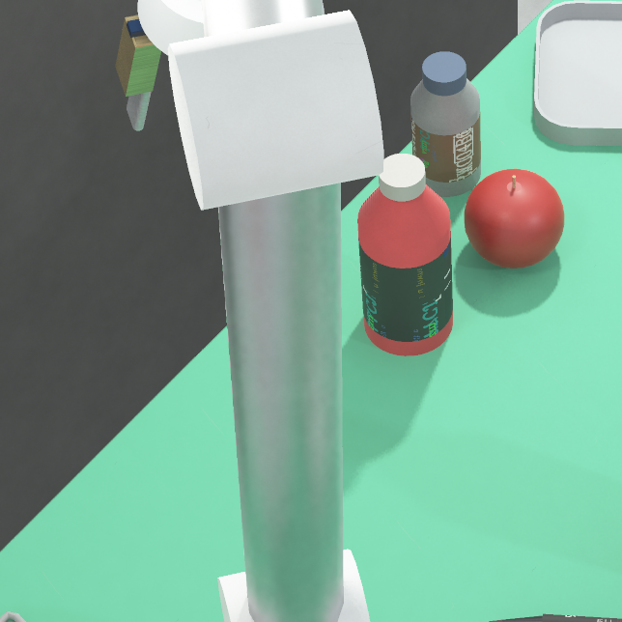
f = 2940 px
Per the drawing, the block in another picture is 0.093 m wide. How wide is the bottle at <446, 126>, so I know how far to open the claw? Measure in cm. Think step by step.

Depth ≈ 202.4 cm
Edges: (412, 125), (479, 123)
Size in pixels = √((479 − 412)² + (125 − 123)²) = 67 px
Physical size = depth × size in pixels ÷ focal length = 202.4 × 67 ÷ 2940 = 4.6 cm
